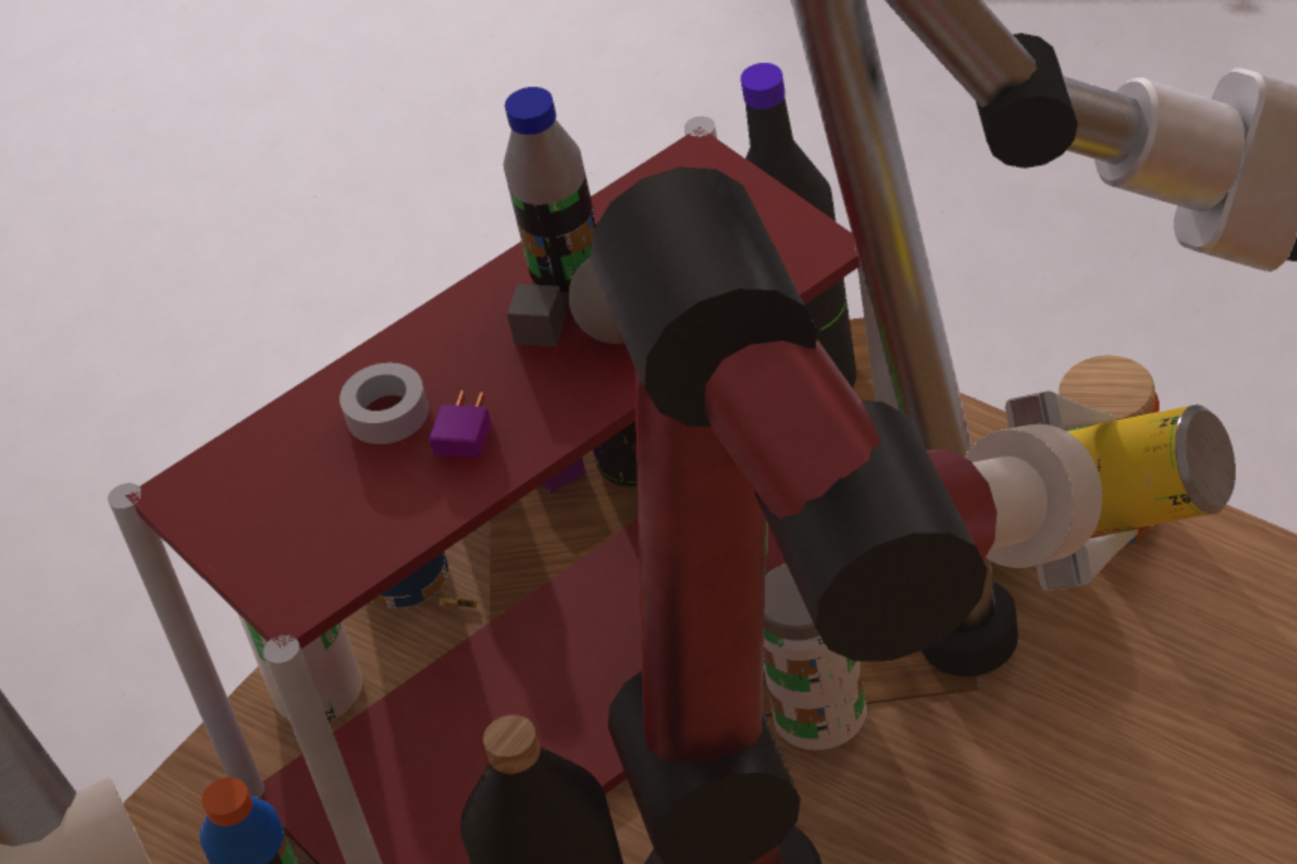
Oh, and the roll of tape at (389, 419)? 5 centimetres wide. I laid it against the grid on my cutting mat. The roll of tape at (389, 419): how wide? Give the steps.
True span = 5.0 cm (your figure)
Answer: 5.0 cm
